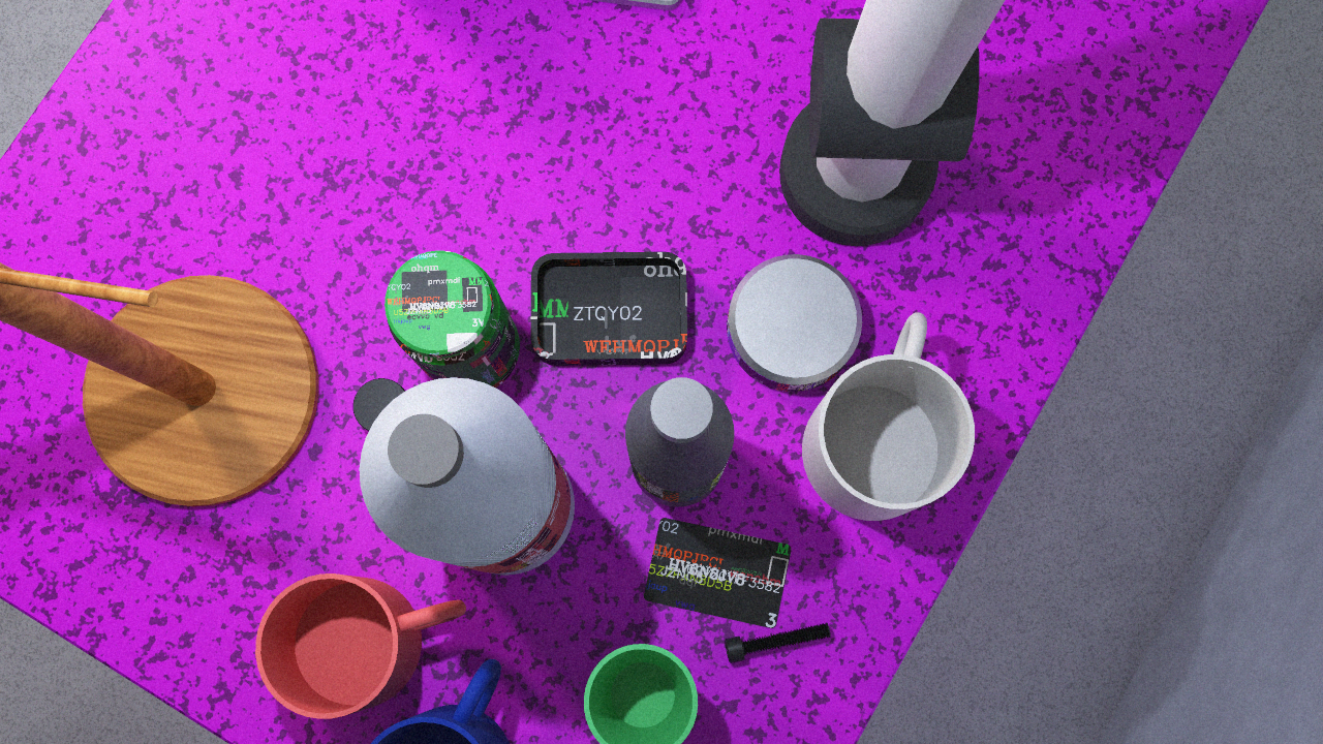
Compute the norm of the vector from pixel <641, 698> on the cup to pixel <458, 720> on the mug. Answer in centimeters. Straight-line distance, pixel <641, 698> on the cup to pixel <458, 720> on the mug: 13.3 centimeters.
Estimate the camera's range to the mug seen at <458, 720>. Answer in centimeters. In camera coordinates, the mug seen at <458, 720> has a depth of 78 centimeters.
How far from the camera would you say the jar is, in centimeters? The jar is at a depth of 77.3 centimeters.
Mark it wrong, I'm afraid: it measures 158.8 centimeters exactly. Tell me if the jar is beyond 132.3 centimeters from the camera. Yes.
